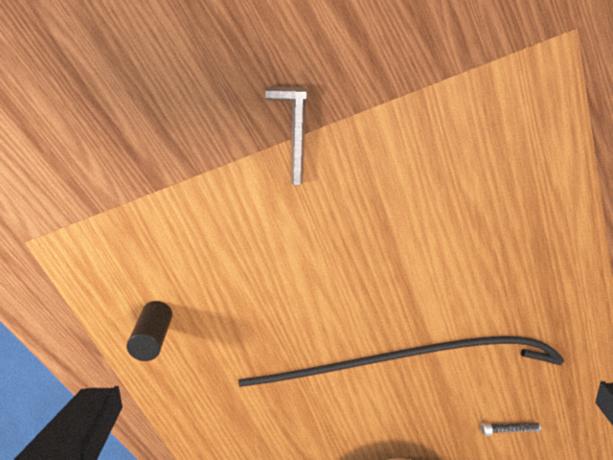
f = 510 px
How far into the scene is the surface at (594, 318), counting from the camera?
44.7 centimeters
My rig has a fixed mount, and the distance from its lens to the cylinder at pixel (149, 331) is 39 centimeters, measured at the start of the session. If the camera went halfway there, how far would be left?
19.5 centimeters
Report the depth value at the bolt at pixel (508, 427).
49.2 centimeters
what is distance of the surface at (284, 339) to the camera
44.9 centimeters
